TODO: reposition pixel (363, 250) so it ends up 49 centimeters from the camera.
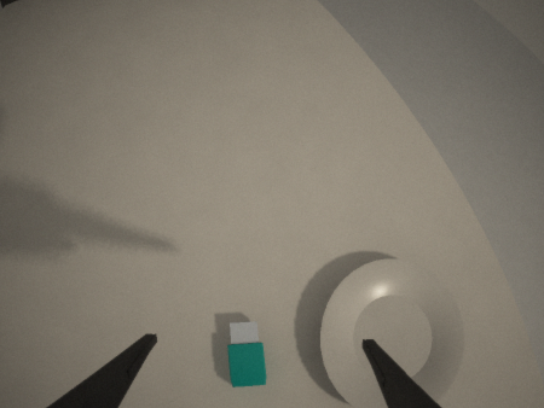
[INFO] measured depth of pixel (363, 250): 28 centimeters
